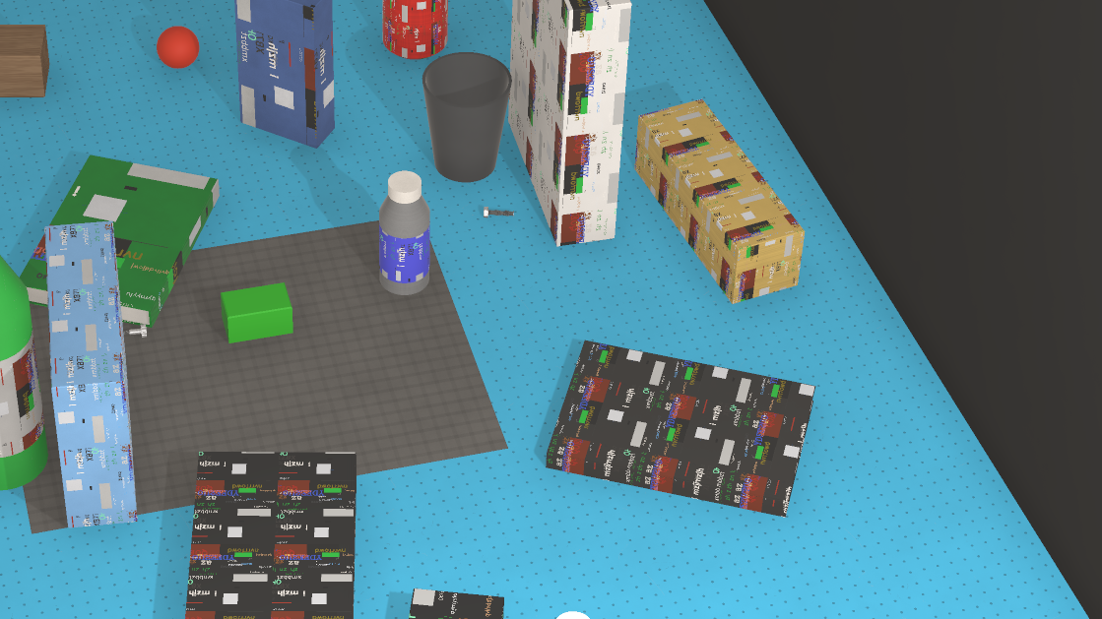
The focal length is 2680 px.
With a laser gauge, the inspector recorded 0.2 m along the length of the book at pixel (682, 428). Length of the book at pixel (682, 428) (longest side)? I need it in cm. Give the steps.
Actual size = 20.0 cm (your figure)
There's nothing to calculate: the length is 20.0 cm.
